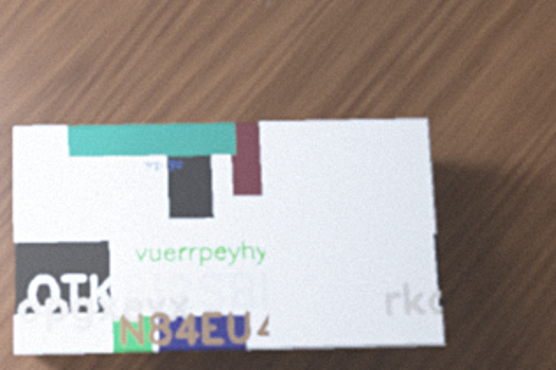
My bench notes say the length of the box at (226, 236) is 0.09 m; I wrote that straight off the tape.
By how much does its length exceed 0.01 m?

It works out to 0.08 m.

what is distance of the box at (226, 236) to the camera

0.28 m.

